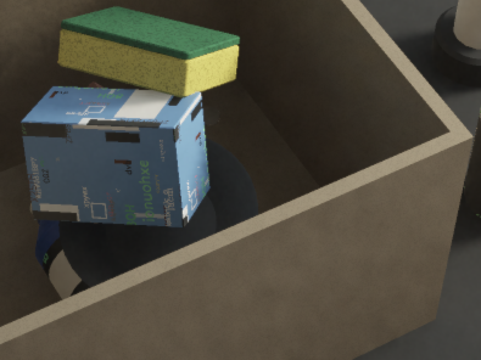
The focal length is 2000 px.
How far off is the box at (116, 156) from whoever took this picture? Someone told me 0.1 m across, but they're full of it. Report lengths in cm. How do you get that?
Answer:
Real size ~ 12.8 cm
Endpoints: (24, 151), (205, 161)
Apparent size = sqrt((205 - 24)**2 + (161 - 151)**2) = 181 px
Depth = focal length * real size / apparent size = 2000 * 12.8 / 181 = 141.4 cm
